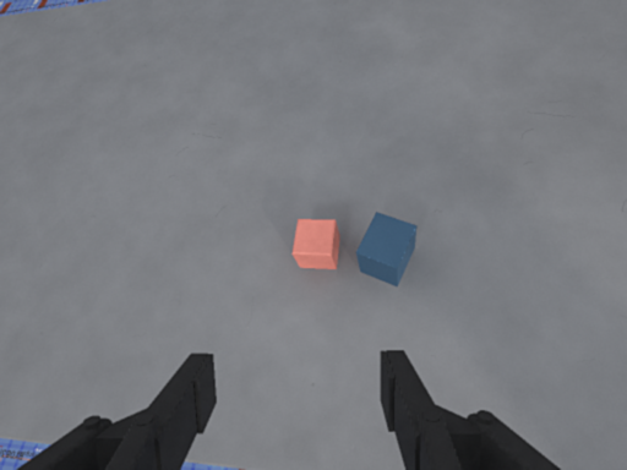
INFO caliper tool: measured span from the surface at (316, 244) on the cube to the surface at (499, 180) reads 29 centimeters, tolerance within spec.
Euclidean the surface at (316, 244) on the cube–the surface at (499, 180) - 29 centimeters
